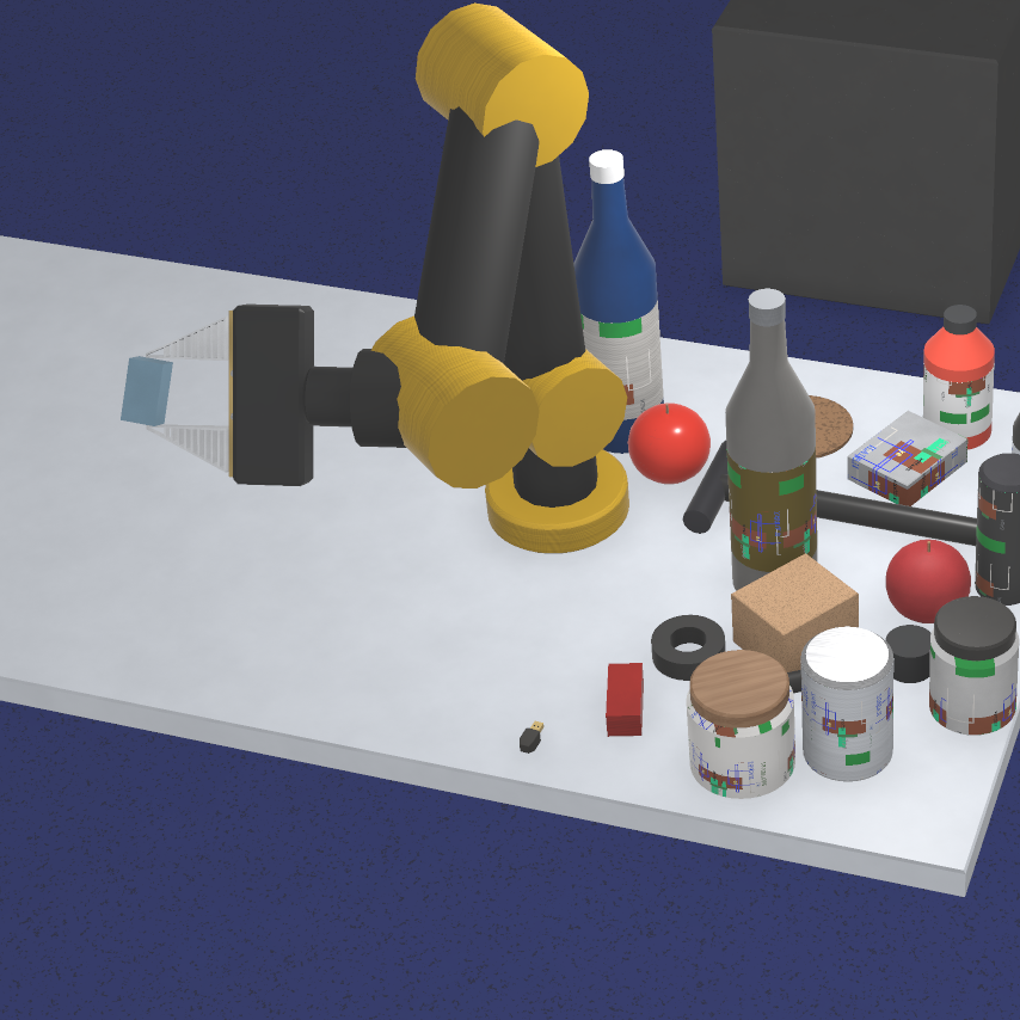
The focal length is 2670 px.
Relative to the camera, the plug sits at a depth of 7.2 feet.
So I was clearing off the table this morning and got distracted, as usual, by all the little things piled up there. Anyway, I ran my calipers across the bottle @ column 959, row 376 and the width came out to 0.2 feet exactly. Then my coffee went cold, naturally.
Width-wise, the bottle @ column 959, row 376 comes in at 0.2 feet.
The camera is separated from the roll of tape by 7.2 feet.
